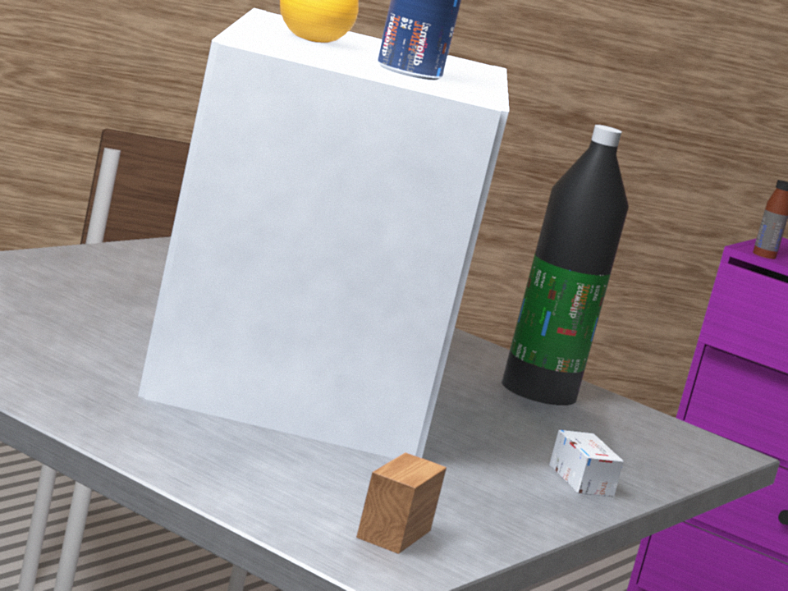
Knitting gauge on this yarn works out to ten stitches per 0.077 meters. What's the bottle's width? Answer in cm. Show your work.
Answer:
Depth ≈ 208.2 cm
Edges: (534, 254), (610, 274)
Apparent size = √((610 − 534)² + (274 − 254)²) = 79 px
Focal length ≈ 1870 px
True size = depth × apparent size ÷ focal length = 208.2 × 79 ÷ 1870 = 8.8 cm
